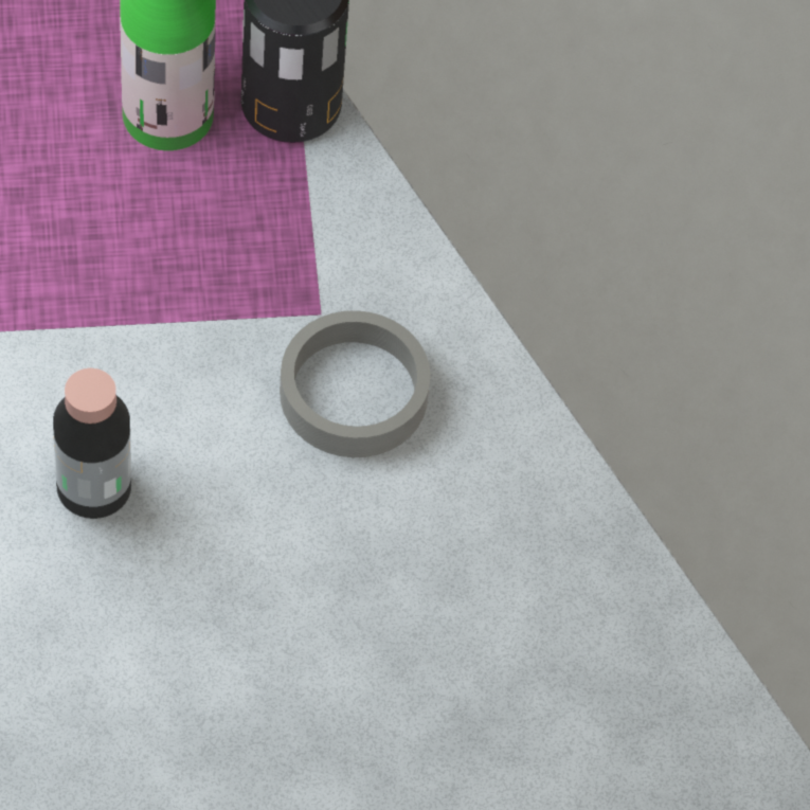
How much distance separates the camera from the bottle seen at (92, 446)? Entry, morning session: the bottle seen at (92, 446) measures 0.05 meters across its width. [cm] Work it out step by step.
Real size = 5.0 cm (your figure)
Opposite edges: (54, 443), (130, 443)
Apparent size = 130 − 54 = 76 px
Focal length ≈ 3450 px
Depth = focal length × real size / apparent size = 3450 × 5.0 / 76 = 227.0 cm
